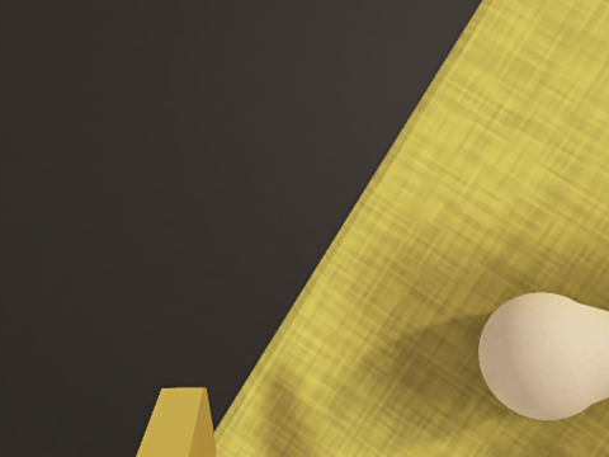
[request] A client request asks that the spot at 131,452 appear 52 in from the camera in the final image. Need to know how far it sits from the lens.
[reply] 48 in
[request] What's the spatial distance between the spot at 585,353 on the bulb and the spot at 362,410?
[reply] 2 in
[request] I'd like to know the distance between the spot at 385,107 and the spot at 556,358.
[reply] 38 in
